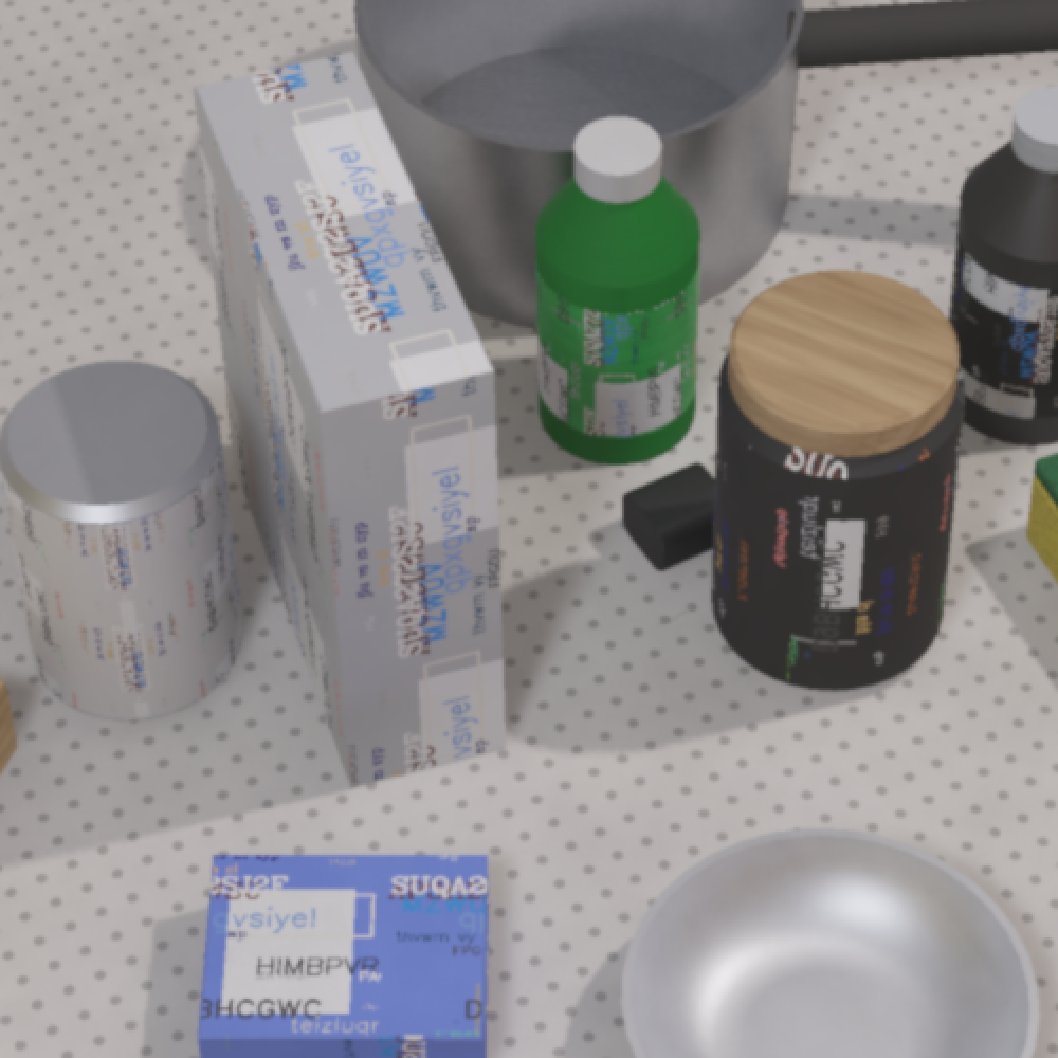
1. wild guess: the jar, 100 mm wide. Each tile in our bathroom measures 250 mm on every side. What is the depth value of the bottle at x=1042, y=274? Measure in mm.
Approx. 1278 mm
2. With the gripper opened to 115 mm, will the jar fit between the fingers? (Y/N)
Y
